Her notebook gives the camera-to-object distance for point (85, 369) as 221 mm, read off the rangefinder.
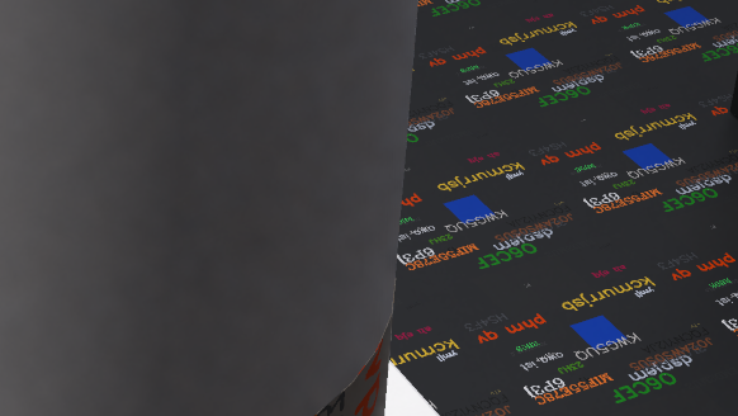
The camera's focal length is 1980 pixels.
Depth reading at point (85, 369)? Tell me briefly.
Measured from the camera, point (85, 369) is 221 mm away.
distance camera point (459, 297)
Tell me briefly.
The camera depth at point (459, 297) is 1997 mm.
